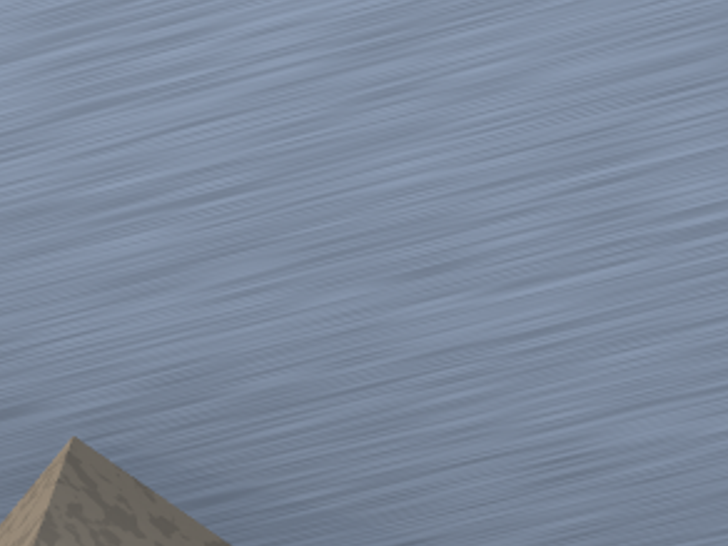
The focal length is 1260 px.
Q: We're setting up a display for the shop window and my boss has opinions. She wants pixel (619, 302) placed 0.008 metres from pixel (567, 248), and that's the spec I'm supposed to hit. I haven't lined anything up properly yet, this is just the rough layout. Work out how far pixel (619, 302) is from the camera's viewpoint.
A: ~0.116 metres.
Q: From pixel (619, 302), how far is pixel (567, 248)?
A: ~0.007 metres.
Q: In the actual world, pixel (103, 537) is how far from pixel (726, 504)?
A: ~0.06 metres.
